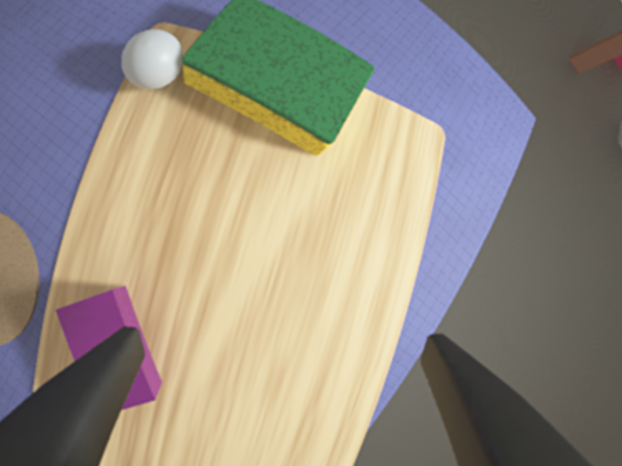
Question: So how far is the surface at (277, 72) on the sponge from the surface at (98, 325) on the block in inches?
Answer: 7 inches.

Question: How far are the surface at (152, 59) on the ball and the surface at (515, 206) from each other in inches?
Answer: 59 inches.

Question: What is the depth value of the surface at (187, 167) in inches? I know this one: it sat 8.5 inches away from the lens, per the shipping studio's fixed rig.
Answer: 8.5 inches.

